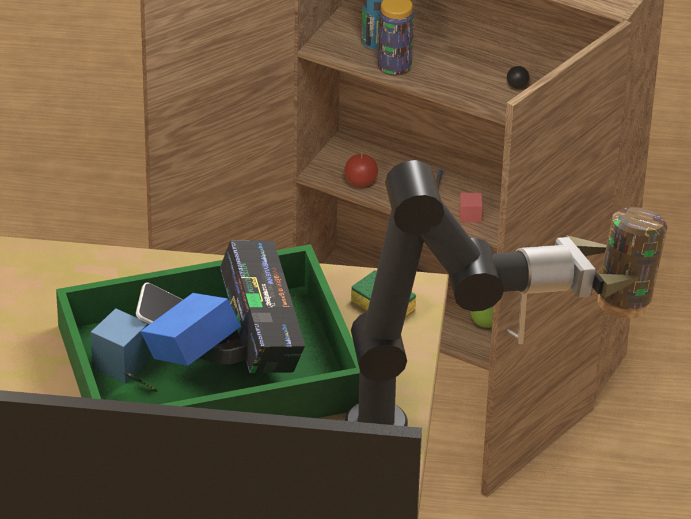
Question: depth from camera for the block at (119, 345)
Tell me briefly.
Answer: 14.2 ft from the camera.

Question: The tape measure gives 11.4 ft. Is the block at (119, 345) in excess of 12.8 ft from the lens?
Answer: nope

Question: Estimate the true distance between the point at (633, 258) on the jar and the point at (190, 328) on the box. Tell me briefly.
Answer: I get 1.7 ft.

